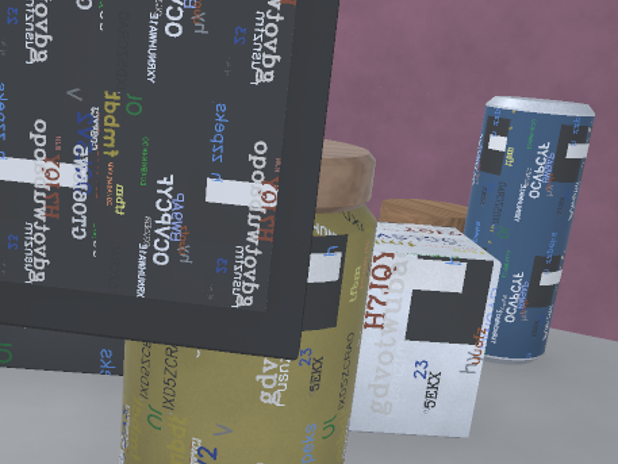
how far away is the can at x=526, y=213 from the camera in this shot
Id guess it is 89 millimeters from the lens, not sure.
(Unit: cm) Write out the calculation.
Actual size: about 5.2 cm
Edge pixels: (465, 220), (569, 238)
Size in the image = sqrt((569 - 465)^2 + (238 - 220)^2) = 106 px
Focal length: about 870 px
Depth = focal length * actual size / size in the image = 870 * 5.2 / 106 = 42.7 cm
